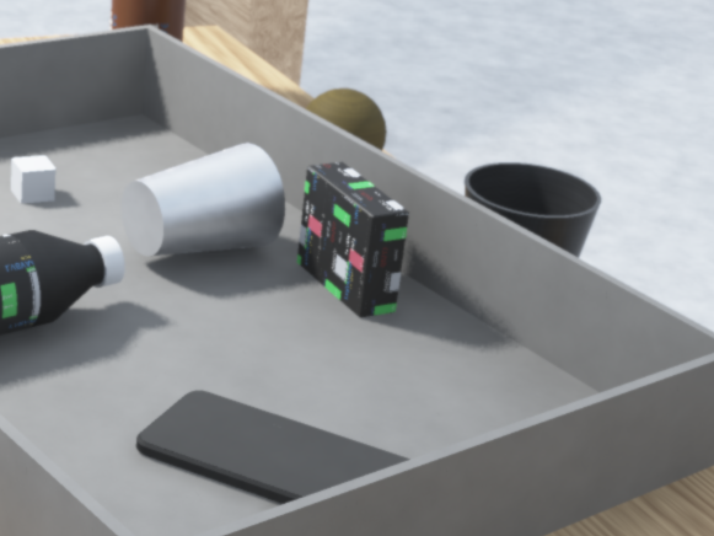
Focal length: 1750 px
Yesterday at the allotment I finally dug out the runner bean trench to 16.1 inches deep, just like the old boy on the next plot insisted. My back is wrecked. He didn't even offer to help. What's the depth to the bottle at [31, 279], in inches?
40.2 inches

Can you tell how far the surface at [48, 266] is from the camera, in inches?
40.5 inches

